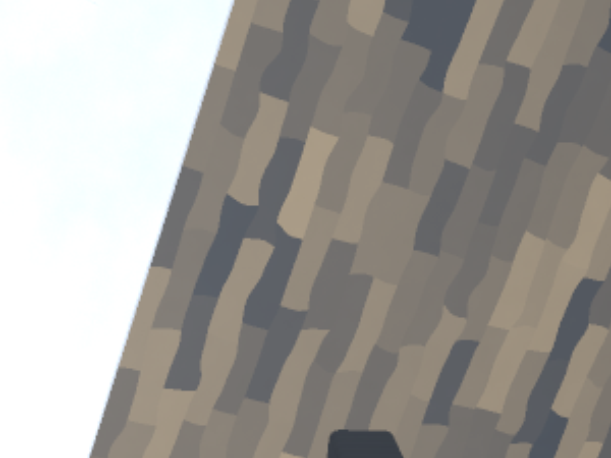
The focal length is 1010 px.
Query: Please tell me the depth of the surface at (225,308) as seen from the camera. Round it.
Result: 133 centimetres
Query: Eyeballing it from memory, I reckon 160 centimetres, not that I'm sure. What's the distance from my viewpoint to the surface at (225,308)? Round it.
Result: 133 centimetres
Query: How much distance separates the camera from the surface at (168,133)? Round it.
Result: 46 centimetres
